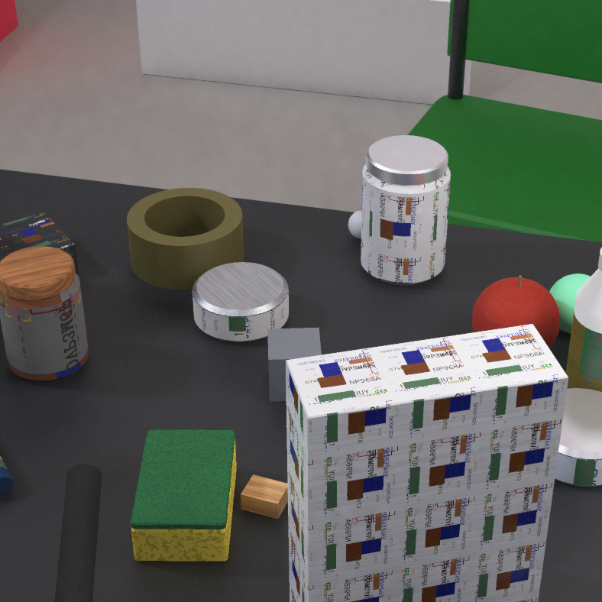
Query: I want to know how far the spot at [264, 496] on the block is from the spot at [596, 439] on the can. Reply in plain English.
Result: roughly 25.3 centimeters
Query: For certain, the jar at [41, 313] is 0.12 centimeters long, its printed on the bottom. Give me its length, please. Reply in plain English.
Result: Roughly 11.1 centimeters. The 0.12 centimeters figure must have the wrong number or unit.
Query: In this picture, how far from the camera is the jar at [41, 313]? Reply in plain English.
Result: The camera is 103.9 centimeters from the jar at [41, 313].
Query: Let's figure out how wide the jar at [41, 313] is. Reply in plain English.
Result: It measures about 6.6 centimeters.
